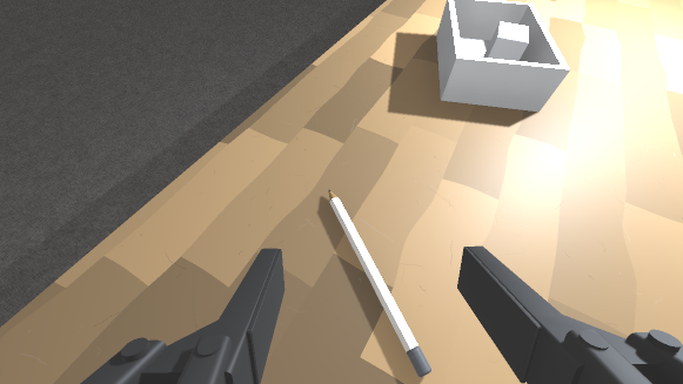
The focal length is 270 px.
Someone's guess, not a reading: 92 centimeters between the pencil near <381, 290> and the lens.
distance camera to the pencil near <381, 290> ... 19 centimeters
